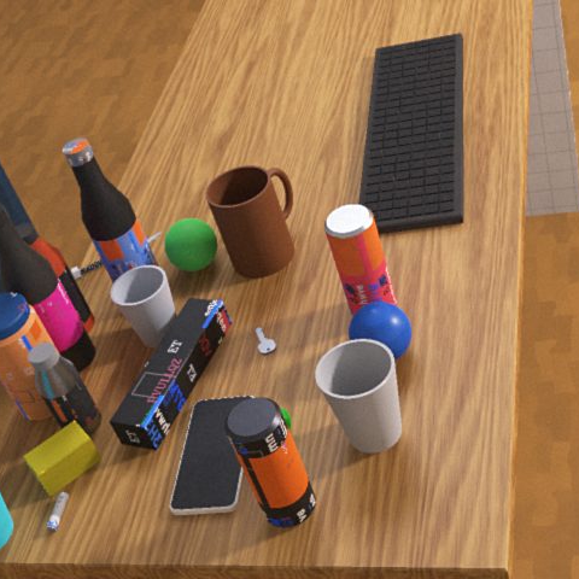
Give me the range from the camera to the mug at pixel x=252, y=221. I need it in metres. 1.27 m
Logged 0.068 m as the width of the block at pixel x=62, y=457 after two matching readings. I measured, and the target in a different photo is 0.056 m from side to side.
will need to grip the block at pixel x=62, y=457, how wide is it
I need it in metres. 0.068 m
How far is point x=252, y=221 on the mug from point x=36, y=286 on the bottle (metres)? 0.261 m
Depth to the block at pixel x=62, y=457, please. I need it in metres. 1.142 m
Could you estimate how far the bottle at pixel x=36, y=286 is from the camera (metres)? 1.209 m
